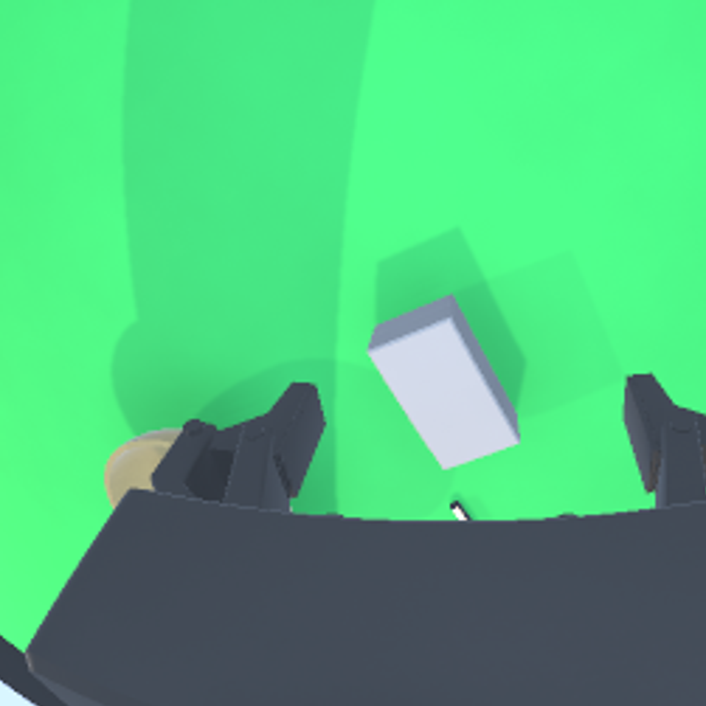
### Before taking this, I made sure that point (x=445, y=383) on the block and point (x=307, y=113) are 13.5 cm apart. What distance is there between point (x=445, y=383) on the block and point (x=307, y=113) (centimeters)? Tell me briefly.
The stated value is 13.5 cm.

